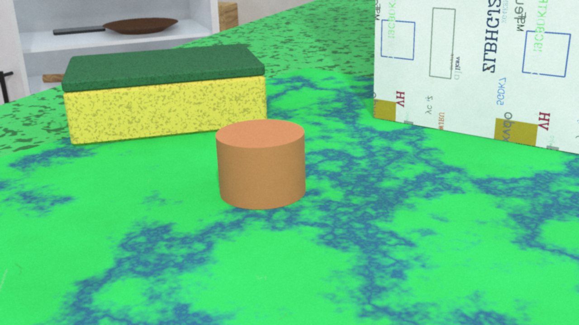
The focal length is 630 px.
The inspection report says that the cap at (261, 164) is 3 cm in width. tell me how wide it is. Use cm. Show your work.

Physical size = 3.0 cm (given)
There's nothing to calculate: the width is 3.0 cm.
